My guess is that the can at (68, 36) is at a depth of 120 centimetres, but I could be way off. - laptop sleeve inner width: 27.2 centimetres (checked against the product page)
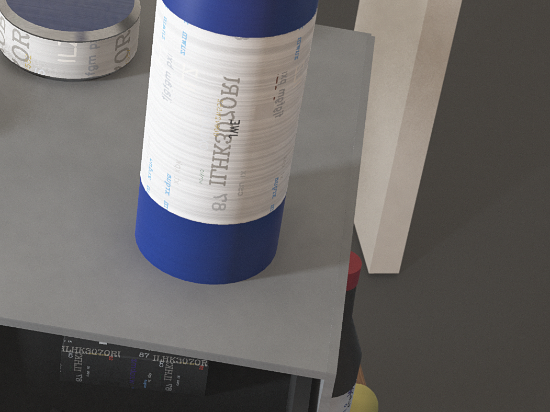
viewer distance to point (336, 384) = 124.4 centimetres
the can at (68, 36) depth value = 92.3 centimetres
